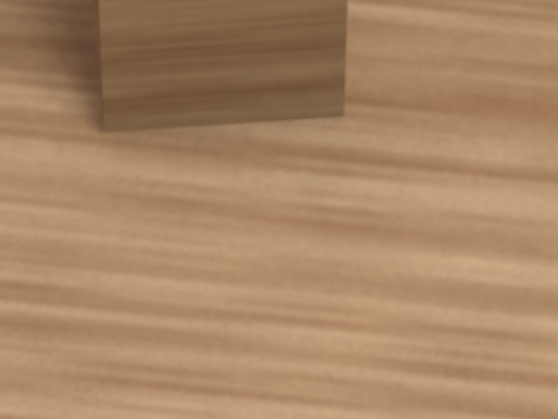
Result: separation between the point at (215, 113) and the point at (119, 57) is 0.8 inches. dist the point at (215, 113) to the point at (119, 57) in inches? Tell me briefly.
It's 0.8 inches.
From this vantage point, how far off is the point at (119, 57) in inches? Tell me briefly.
It's 26.4 inches away.
